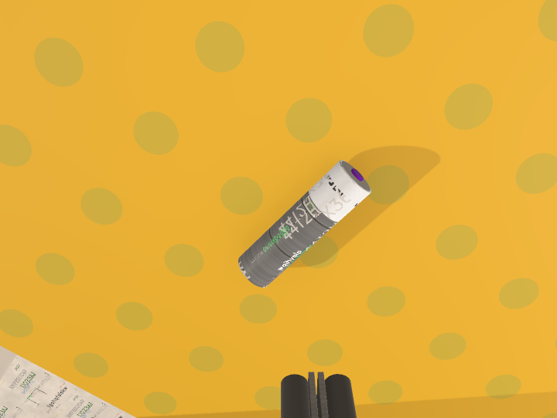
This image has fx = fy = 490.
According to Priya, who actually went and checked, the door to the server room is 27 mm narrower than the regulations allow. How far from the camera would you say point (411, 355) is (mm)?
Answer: 260 mm
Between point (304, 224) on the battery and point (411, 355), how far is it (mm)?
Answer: 108 mm
